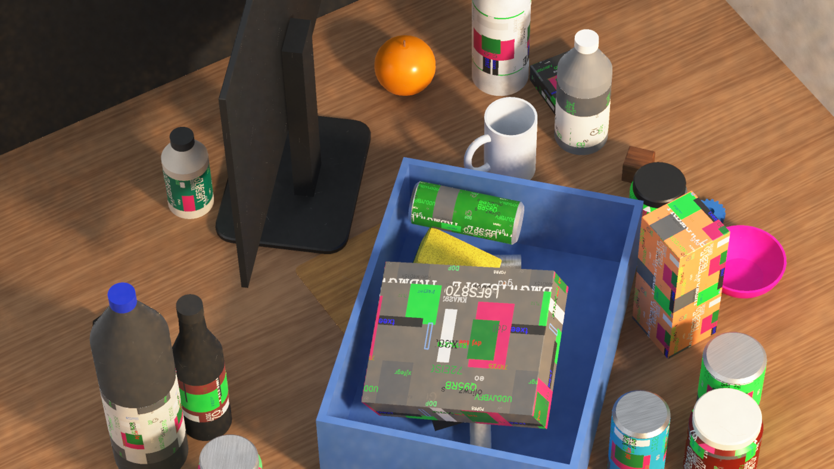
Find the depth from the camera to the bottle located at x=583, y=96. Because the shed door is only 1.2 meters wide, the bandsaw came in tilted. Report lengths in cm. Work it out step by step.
Physical span ≈ 6.8 cm
Opposite edges: (556, 90), (610, 93)
Apparent span = √((610 − 556)² + (93 − 90)²) = 54 px
Focal length ≈ 2370 px
Distance = focal length × physical span / apparent span = 2370 × 6.8 / 54 = 298.4 cm
